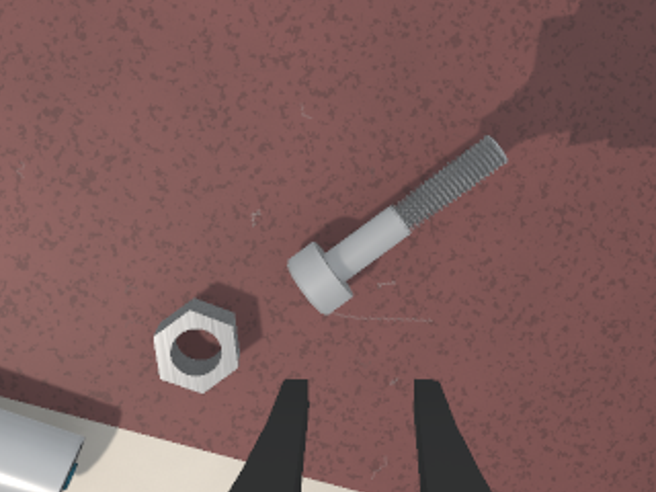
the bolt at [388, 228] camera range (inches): 9.1
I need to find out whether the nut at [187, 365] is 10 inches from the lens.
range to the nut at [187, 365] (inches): 9.7
